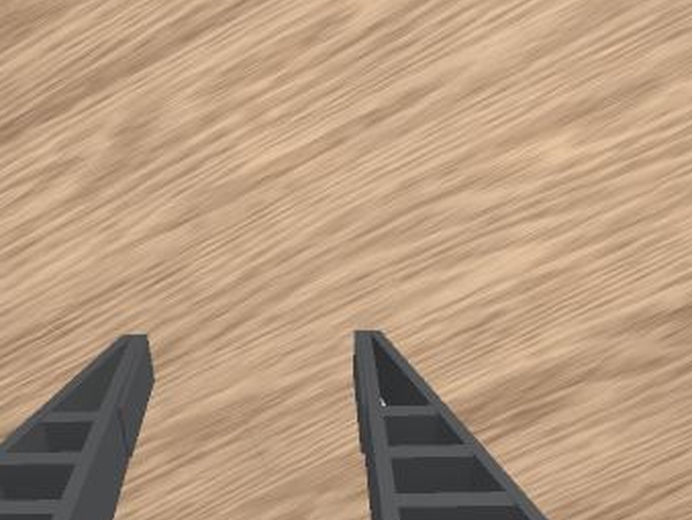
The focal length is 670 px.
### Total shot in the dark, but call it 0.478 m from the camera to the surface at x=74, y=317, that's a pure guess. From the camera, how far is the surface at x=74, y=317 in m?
0.241

